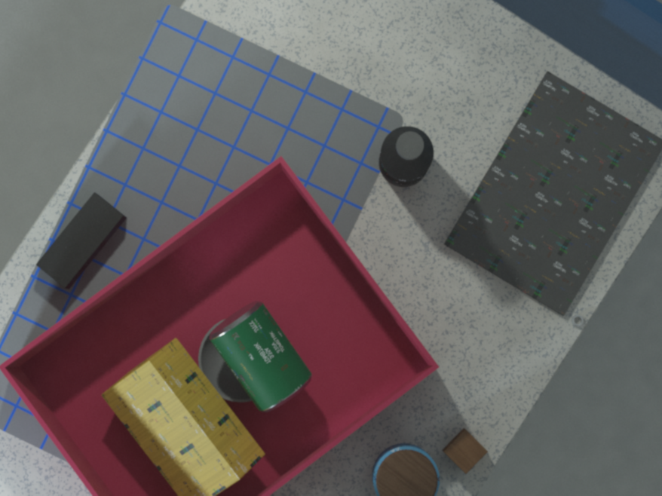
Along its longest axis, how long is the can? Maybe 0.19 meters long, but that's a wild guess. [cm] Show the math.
Depth ~ 255.1 cm
Edges: (231, 314), (289, 398)
Size in pixels = sqrt((289 - 231)**2 + (398 - 314)**2) = 102 px
Focal length ~ 2230 px
Real size = depth * size in pixels / focal length = 255.1 * 102 / 2230 = 11.7 cm
